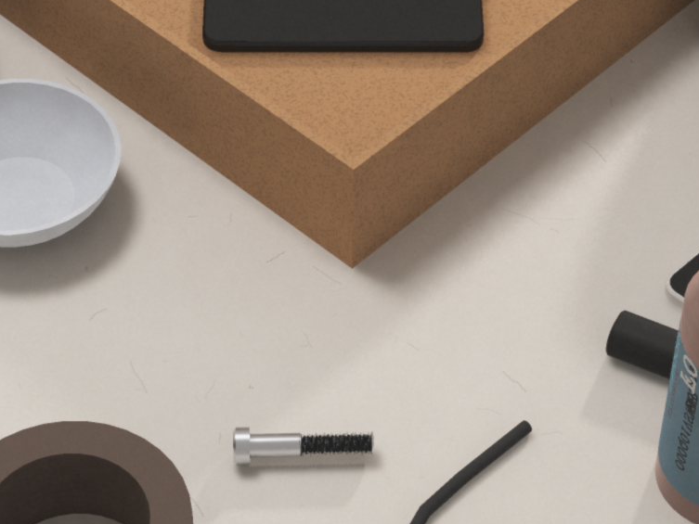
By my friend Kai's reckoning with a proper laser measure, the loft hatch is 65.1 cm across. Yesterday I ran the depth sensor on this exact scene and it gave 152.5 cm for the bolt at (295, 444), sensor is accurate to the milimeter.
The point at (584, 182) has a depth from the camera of 170.4 cm.
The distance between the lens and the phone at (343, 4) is 180.3 cm.
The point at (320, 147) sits 158.8 cm from the camera.
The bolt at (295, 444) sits 152.5 cm from the camera.
